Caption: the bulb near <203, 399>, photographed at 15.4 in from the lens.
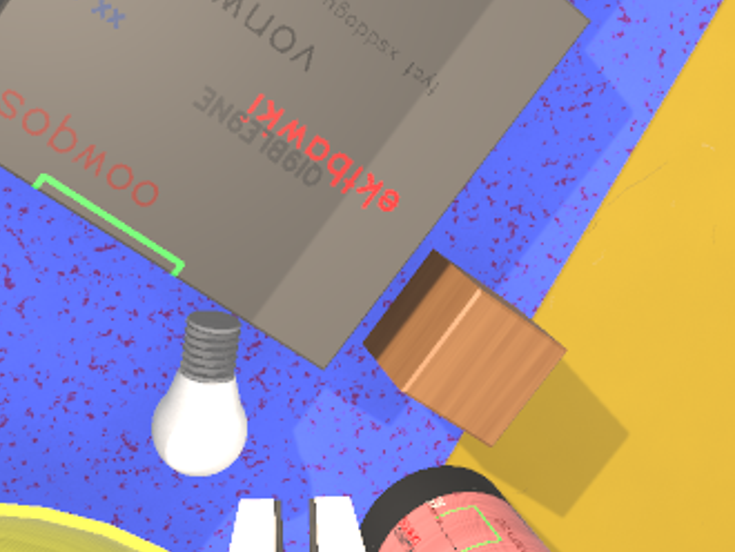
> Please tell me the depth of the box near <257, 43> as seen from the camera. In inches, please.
13.9 in
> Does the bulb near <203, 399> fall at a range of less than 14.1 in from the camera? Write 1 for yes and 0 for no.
0
